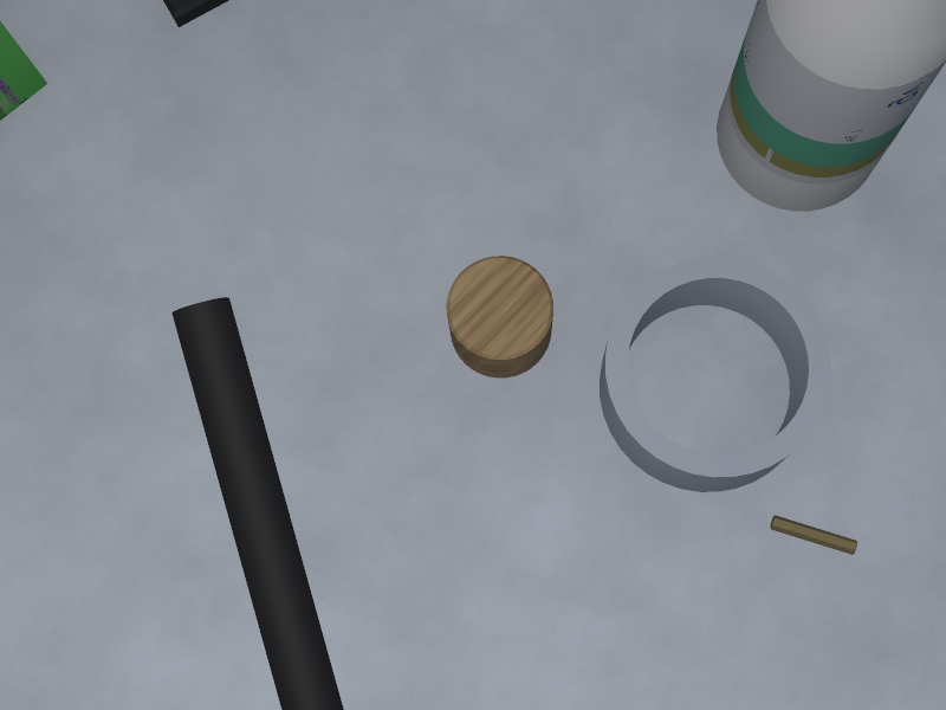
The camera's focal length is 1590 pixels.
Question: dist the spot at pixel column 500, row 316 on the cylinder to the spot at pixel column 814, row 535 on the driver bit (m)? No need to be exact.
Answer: 0.17 m

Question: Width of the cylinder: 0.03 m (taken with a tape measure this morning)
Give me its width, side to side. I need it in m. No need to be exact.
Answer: 0.03 m

